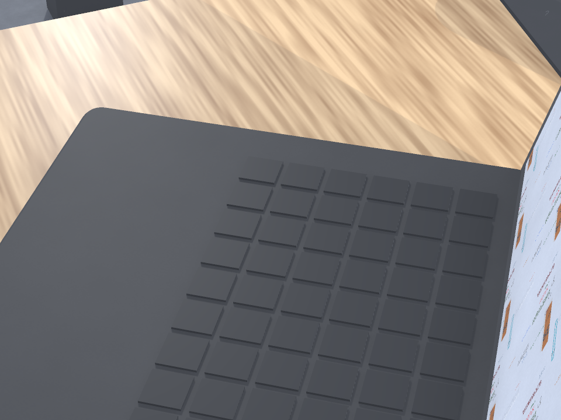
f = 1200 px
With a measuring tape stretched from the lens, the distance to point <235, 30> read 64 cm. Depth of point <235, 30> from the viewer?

64 cm

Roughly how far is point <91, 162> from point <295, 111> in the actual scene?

10.8 cm

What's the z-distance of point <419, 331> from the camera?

44.9 cm

